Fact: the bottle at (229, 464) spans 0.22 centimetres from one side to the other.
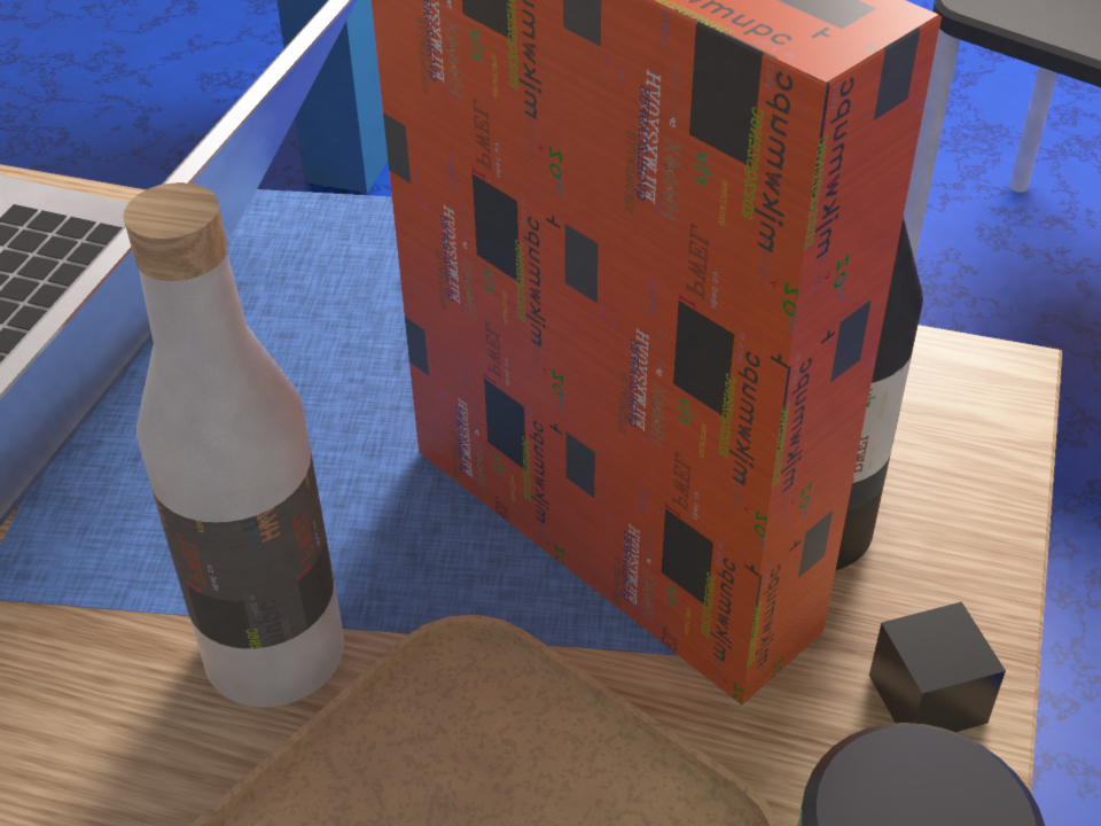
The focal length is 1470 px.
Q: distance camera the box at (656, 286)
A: Depth: 50.5 centimetres.
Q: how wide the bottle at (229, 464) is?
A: It looks closer to 5.8 centimetres, so I'd double-check that 0.22 centimetres.
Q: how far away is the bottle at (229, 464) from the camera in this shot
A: Roughly 51.2 centimetres from the viewpoint.
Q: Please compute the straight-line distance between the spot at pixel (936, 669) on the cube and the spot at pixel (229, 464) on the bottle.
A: About 28.3 centimetres apart.
